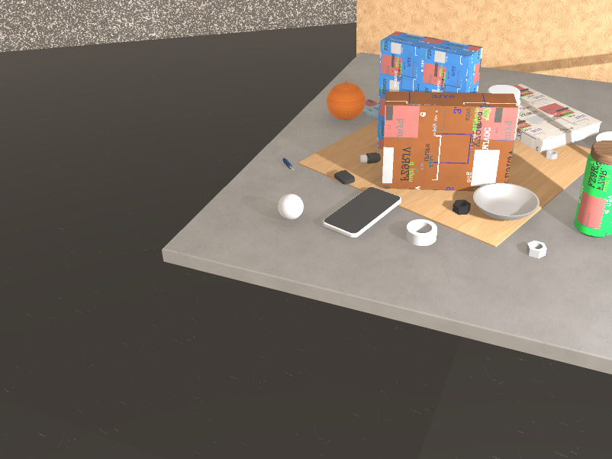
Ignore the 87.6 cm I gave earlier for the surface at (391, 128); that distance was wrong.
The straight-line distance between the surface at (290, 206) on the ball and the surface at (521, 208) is 38.8 cm.
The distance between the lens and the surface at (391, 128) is 120.8 cm.
